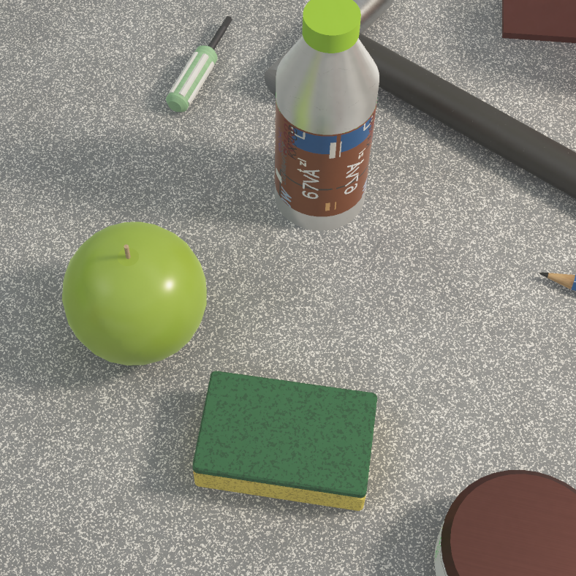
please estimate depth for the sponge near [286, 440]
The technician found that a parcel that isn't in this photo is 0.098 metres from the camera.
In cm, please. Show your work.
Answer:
True span ≈ 6.3 cm
Edge pixels: (276, 498), (293, 381)
Span in the image = √((293 - 276)² + (498 - 381)²) = 118 px
Focal length ≈ 1150 px
Depth = focal length · true span / span in the image = 1150 · 6.3 / 118 = 61.4 cm
